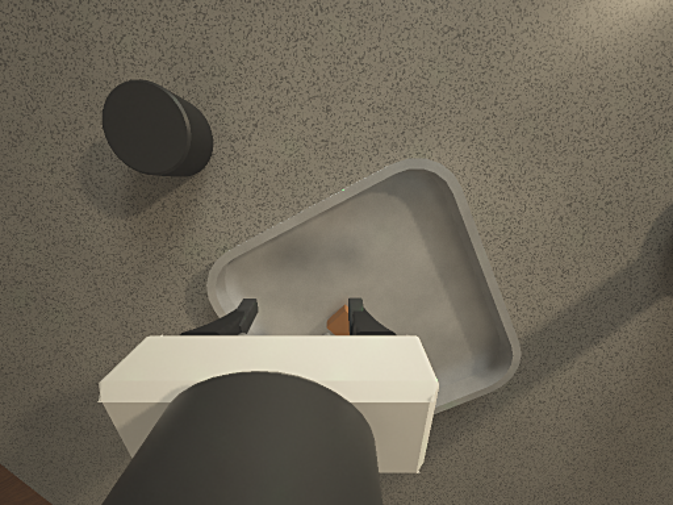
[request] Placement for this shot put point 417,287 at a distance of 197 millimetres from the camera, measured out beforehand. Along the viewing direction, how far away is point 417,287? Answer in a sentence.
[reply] You said it's 197 millimetres.
